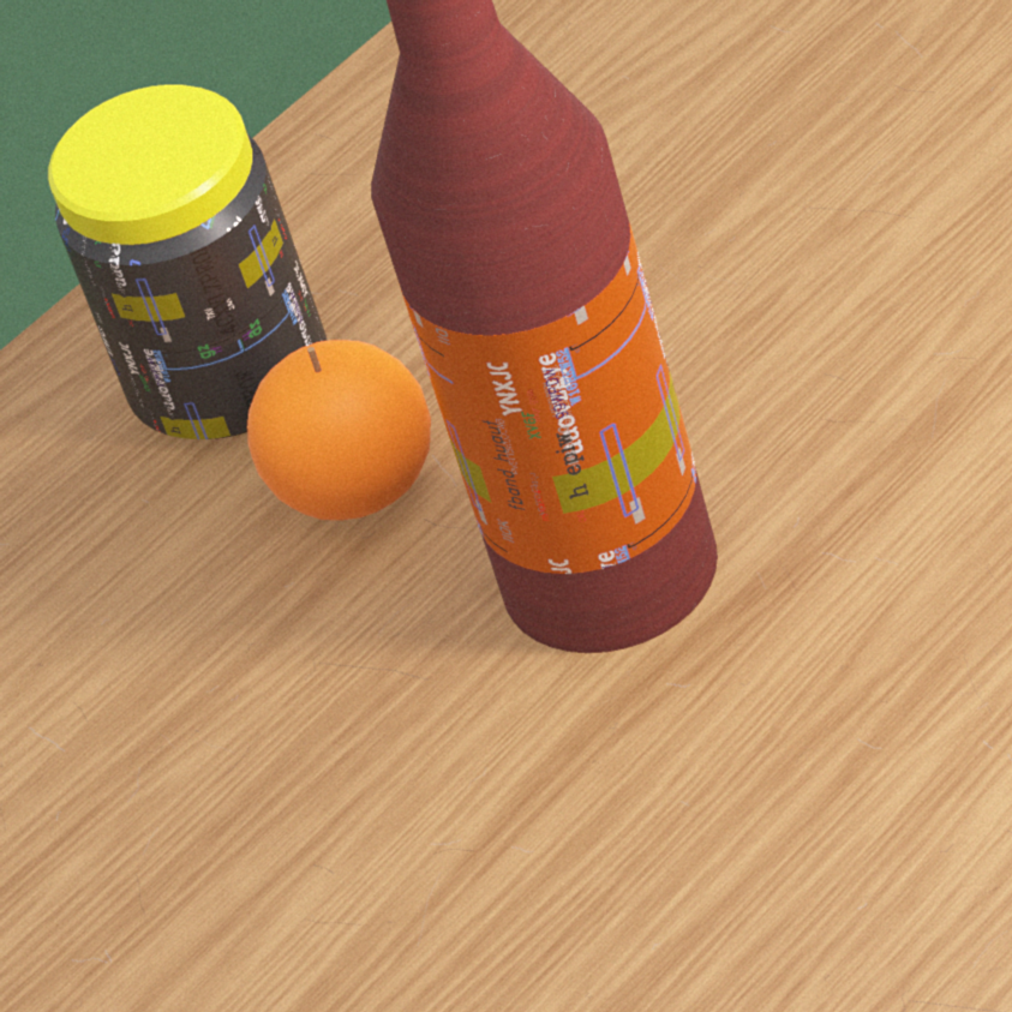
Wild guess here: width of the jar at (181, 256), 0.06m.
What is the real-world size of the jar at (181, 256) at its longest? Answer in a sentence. It's 0.12m long.
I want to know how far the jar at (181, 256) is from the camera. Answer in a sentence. I'd estimate 1.45m.
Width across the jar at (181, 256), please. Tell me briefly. 0.08m, roughly.
